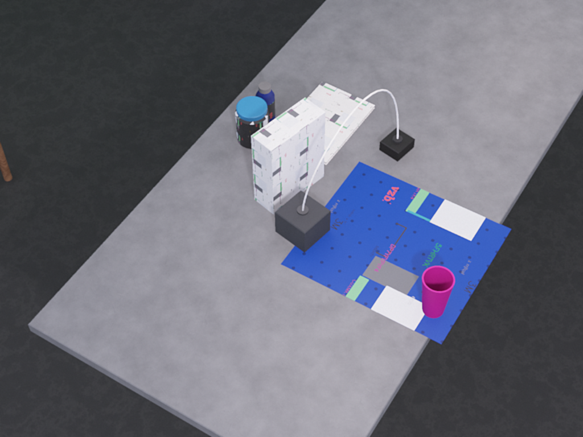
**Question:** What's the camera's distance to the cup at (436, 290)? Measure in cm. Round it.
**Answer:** 214

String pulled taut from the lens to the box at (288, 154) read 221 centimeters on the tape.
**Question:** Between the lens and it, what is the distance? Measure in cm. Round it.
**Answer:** 221

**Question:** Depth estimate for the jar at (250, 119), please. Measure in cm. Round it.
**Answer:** 236

